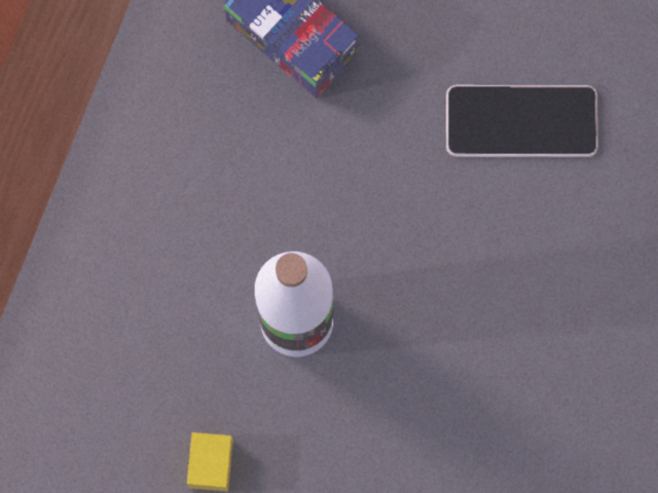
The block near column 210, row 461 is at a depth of 2.88 meters.
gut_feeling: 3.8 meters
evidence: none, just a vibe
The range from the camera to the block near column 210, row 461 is 2.88 meters.
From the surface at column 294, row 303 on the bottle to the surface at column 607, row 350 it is 0.39 meters.
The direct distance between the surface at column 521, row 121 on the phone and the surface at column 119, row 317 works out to 0.47 meters.
